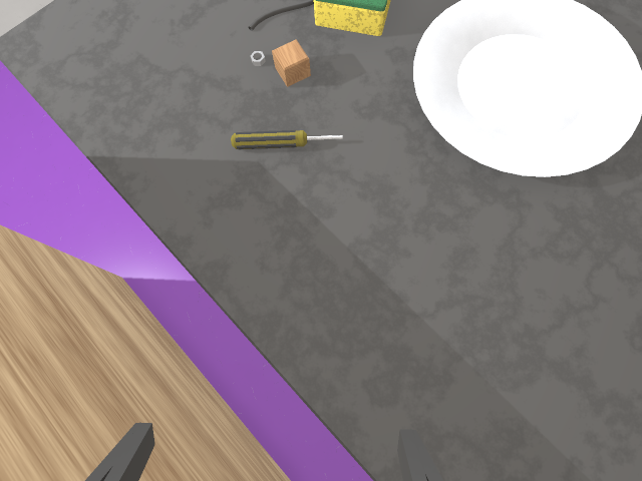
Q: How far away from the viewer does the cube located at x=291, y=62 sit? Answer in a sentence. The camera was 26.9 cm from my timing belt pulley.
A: The depth of the cube located at x=291, y=62 is 38.8 cm.
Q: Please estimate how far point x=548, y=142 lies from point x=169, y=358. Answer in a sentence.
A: The straight-line distance between point x=548, y=142 and point x=169, y=358 is 73.5 cm.
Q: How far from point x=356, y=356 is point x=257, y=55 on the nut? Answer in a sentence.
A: Between point x=257, y=55 on the nut and point x=356, y=356, the distance is 30.9 cm.
